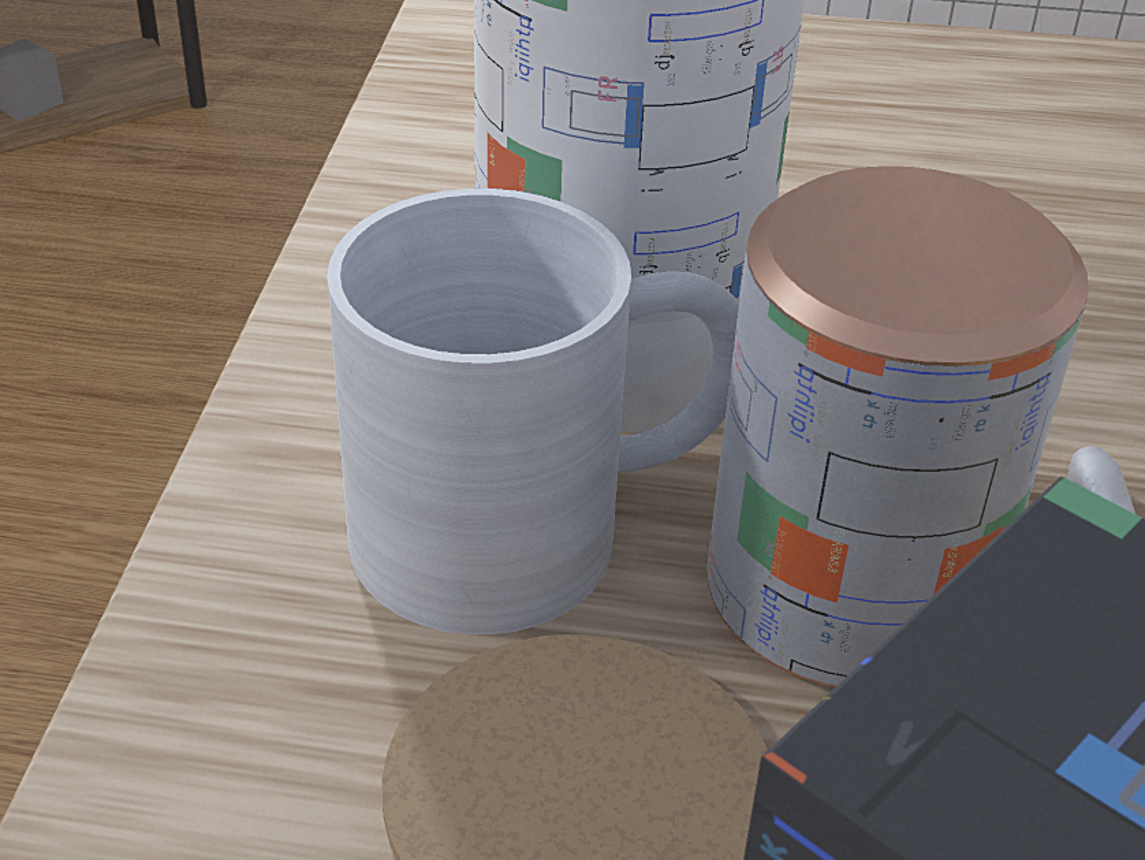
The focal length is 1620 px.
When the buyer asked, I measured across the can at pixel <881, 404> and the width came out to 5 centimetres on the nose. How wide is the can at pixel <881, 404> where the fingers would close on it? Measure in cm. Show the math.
Actual size = 5.0 cm, as given
No estimate is needed, so the answer is 5.0 cm.
